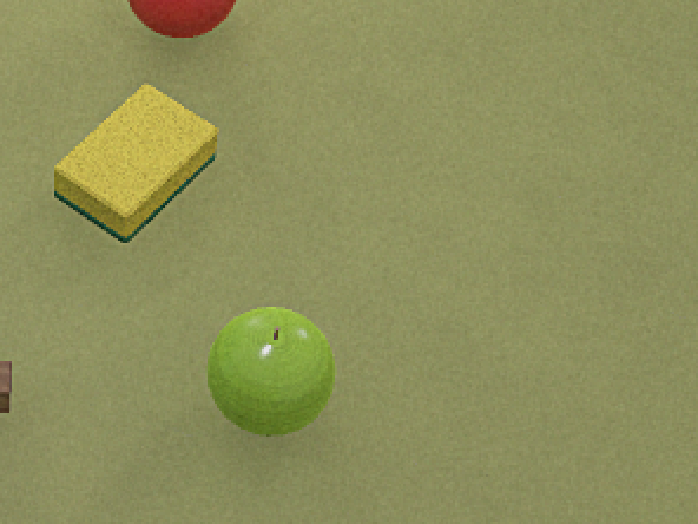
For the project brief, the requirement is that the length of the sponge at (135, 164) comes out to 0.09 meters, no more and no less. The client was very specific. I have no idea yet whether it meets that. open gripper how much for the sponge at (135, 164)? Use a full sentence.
Edge to edge, the sponge at (135, 164) spans 0.07 meters.

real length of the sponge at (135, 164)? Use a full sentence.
The overall length of the sponge at (135, 164) works out to 0.1 meters.

